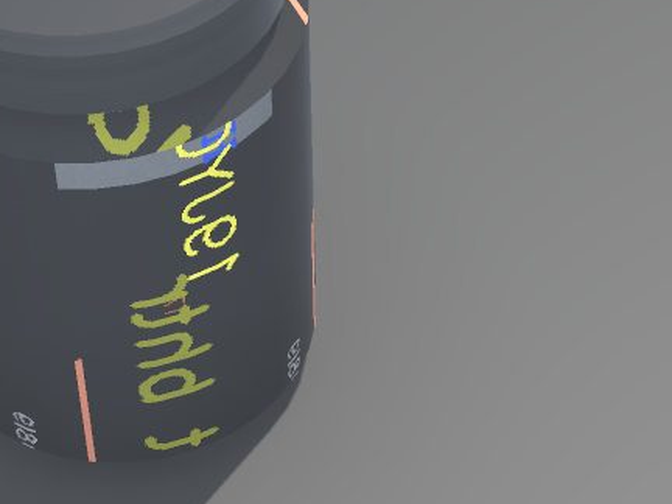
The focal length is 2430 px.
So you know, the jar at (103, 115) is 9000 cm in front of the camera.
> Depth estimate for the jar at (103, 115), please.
Roughly 33.9 cm. The 9000 cm figure must have the wrong number or unit.
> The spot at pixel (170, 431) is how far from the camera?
38.6 cm
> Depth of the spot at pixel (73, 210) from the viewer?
34.6 cm
